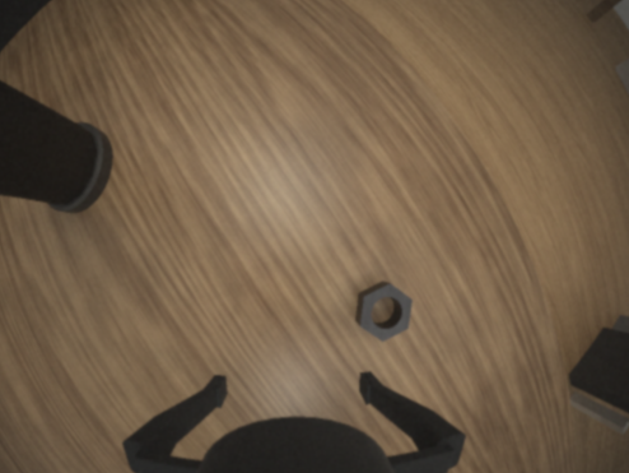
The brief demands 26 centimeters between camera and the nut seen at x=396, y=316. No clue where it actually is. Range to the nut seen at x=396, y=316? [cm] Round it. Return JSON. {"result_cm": 22}
